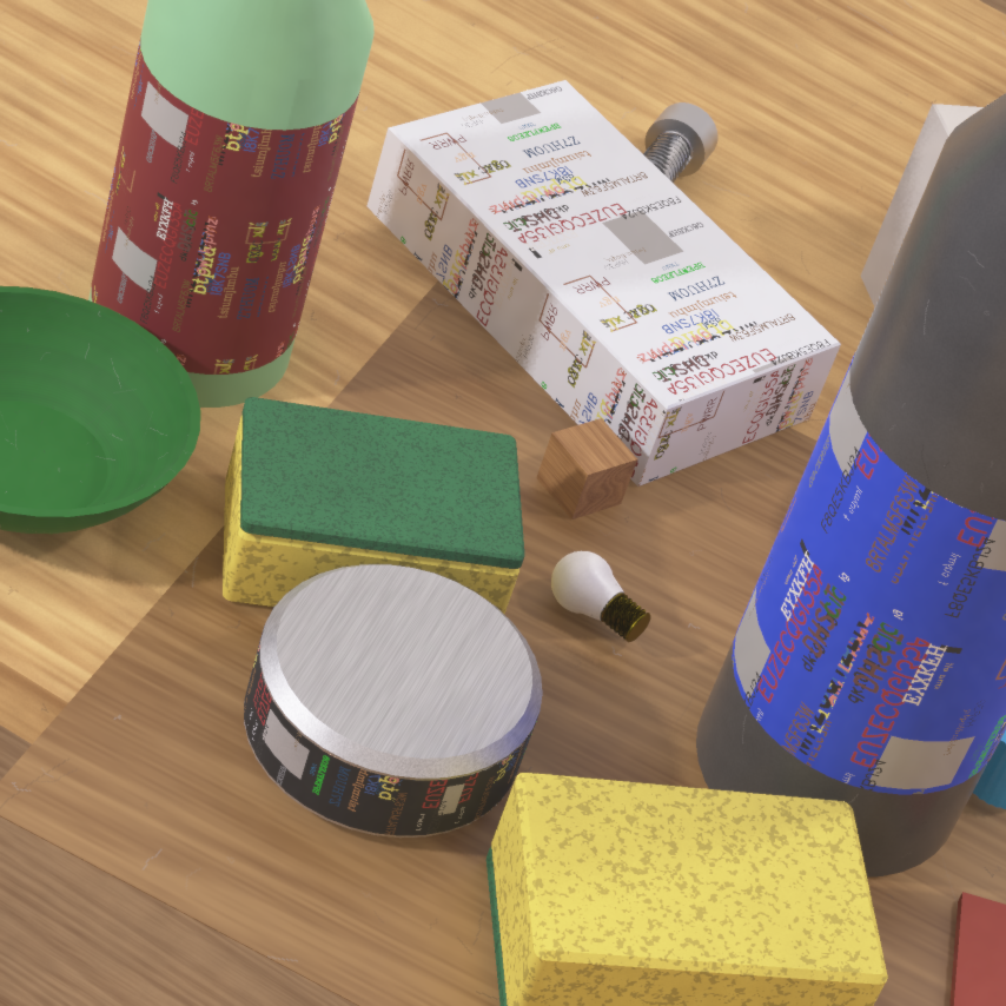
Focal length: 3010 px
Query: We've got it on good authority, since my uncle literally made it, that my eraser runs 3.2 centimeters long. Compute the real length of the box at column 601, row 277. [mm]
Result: 166 mm
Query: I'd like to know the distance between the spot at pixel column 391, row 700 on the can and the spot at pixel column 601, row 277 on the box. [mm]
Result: 221 mm
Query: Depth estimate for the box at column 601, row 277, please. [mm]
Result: 1041 mm
